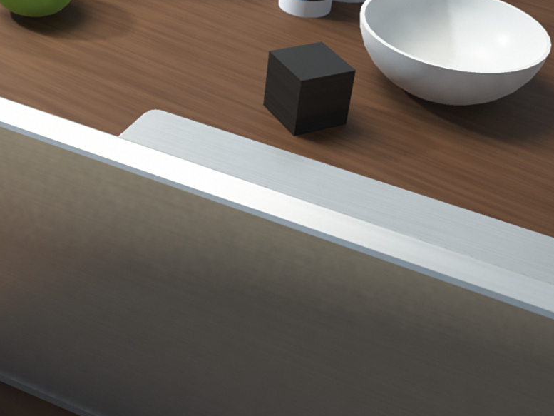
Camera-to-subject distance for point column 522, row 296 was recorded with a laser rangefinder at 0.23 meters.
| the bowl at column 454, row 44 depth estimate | 0.92 meters. |
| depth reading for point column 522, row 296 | 0.23 meters. |
